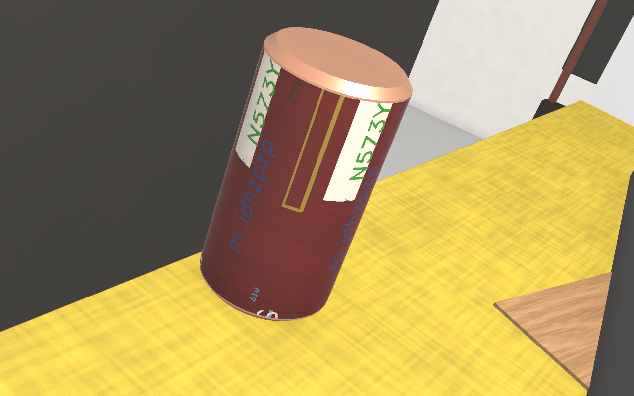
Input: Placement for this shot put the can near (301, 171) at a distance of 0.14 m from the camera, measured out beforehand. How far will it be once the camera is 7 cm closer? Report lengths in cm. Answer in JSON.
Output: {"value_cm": 7}
